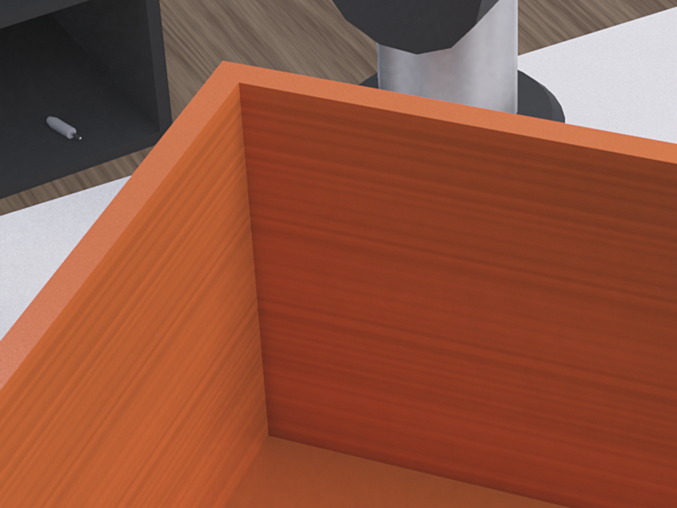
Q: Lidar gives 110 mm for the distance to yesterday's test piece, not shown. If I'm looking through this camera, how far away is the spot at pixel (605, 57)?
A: 787 mm
